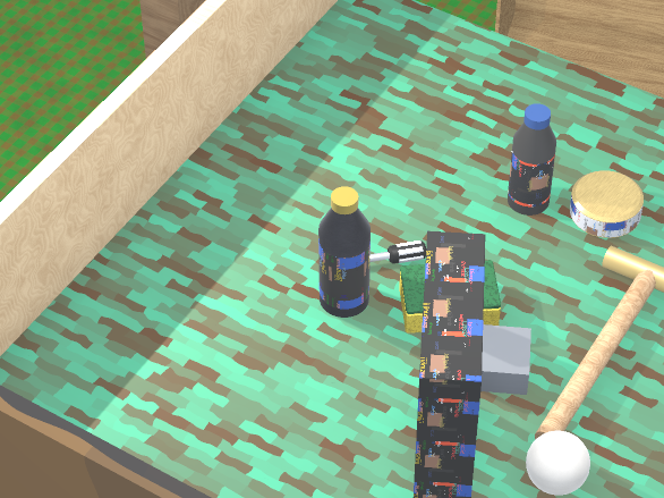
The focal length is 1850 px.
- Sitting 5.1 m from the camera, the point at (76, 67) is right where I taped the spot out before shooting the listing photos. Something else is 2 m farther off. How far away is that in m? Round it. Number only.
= 7.1
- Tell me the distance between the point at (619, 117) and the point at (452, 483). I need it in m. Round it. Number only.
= 0.9
